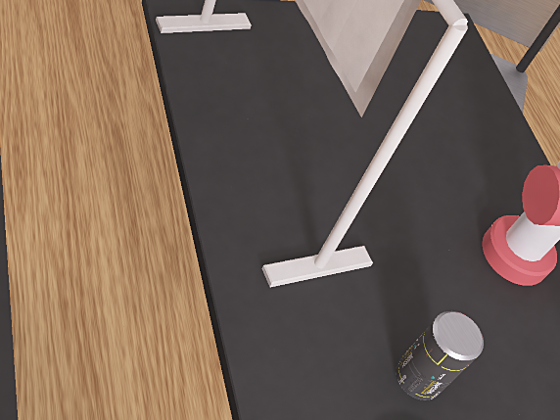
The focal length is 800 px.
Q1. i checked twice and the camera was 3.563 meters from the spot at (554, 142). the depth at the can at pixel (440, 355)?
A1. The can at pixel (440, 355) has a depth from the camera of 1.156 meters.

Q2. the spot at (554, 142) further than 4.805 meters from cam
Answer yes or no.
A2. no

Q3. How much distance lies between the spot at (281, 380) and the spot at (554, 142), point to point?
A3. Measured in 3D, the distance from the spot at (281, 380) to the spot at (554, 142) is 2.713 meters.

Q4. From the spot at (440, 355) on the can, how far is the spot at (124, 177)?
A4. A straight line from the spot at (440, 355) on the can to the spot at (124, 177) would be 1.819 meters long.

